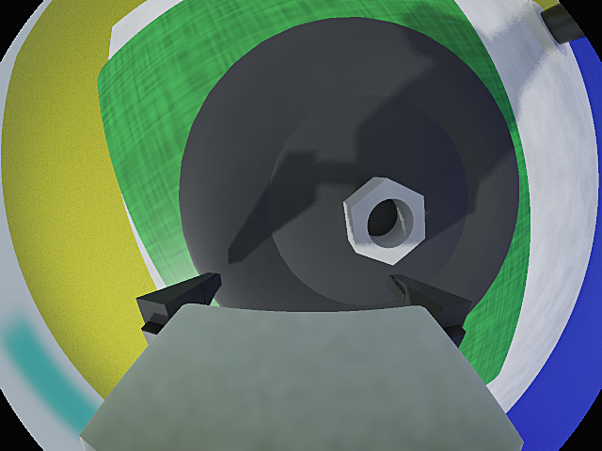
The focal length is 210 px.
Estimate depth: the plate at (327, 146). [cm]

10.8

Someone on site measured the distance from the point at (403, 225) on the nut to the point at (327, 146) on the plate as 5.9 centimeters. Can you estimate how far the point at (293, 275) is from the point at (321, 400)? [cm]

10.3

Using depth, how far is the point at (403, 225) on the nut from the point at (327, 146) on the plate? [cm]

5.9

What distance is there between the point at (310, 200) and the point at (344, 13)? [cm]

12.9

